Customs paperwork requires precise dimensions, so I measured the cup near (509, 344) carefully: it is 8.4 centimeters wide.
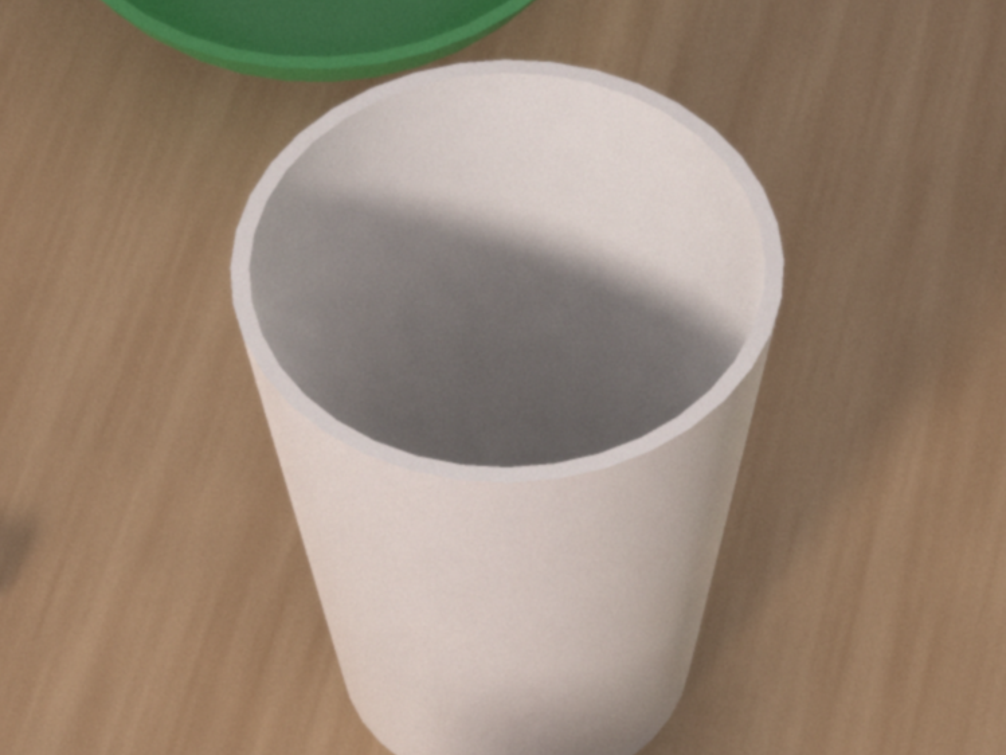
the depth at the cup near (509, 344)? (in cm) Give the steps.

Real size ≈ 8.4 cm (as stated)
Endpoints: (288, 489), (768, 347)
Apparent size = √((768 - 288)² + (489 - 347)²) = 501 px
Focal length ≈ 4810 px
Distance = focal length × real size / apparent size = 4810 × 8.4 / 501 = 80.6 cm
